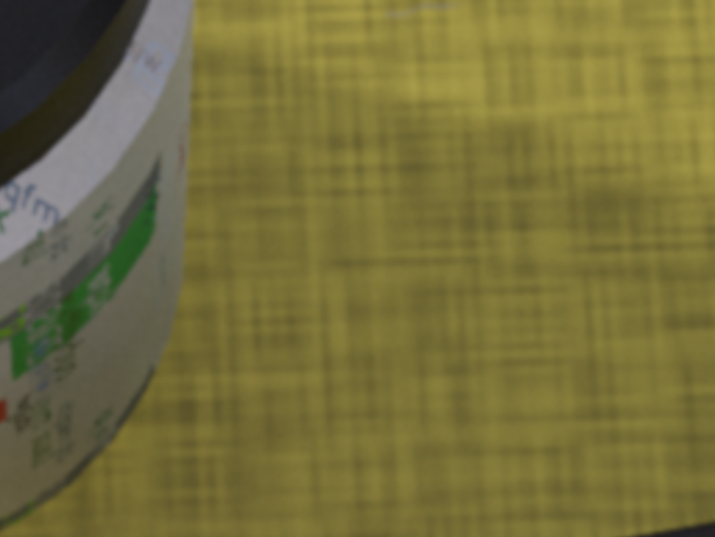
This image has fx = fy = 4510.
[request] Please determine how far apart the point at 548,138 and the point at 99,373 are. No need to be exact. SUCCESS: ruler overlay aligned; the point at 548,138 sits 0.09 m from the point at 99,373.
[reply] It comes to 0.09 m.
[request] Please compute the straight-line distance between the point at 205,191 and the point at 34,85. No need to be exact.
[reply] I get 0.14 m.
